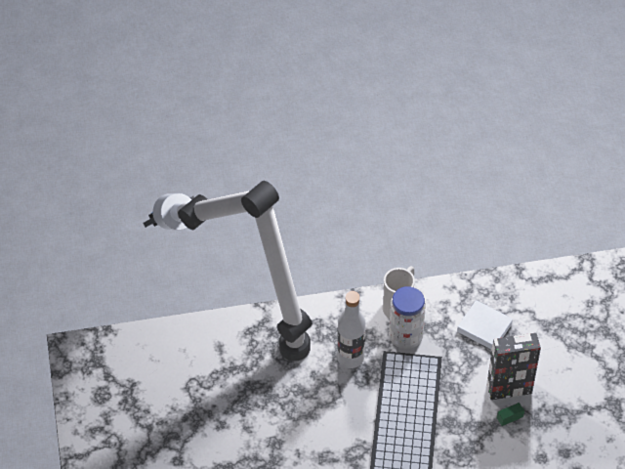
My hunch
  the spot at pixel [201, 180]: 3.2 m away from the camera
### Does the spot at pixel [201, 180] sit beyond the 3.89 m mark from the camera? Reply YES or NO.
YES

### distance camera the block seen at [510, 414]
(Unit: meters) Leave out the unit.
3.69

